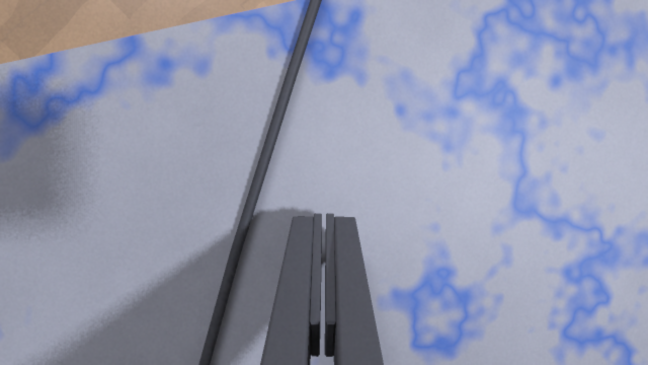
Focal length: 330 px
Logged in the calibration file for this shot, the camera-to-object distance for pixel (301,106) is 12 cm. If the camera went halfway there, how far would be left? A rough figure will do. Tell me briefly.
That comes to 6 cm.

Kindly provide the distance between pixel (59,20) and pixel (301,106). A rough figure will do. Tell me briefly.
I get 8 cm.

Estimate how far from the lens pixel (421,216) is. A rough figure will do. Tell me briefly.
The camera is 13 cm from pixel (421,216).

